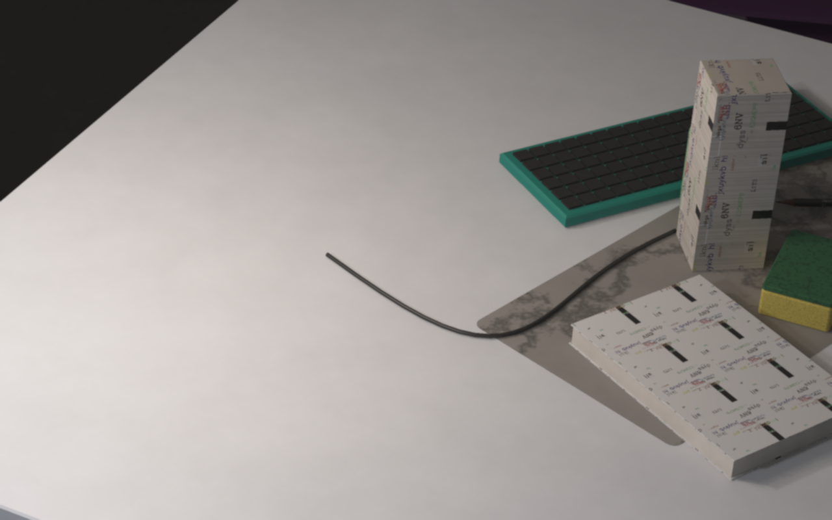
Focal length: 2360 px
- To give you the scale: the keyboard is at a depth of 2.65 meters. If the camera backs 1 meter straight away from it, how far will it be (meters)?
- Going by the figure you gave, it's 3.65 meters.
